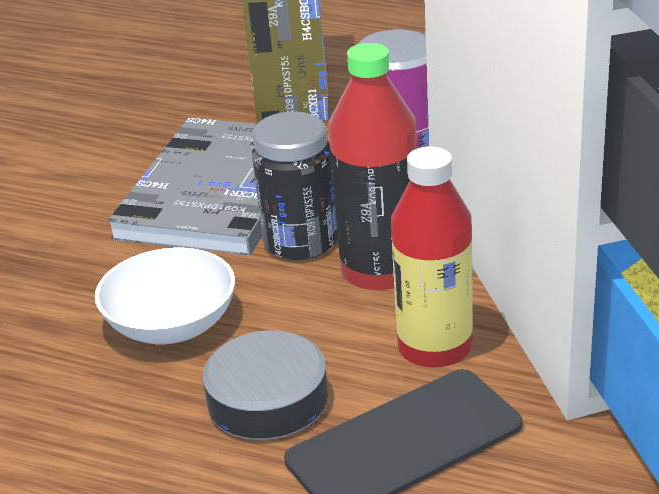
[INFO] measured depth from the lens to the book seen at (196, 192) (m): 1.114
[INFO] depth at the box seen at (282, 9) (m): 1.18
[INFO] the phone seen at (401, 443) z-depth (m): 0.851
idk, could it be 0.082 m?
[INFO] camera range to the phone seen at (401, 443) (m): 0.851
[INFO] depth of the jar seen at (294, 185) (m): 1.005
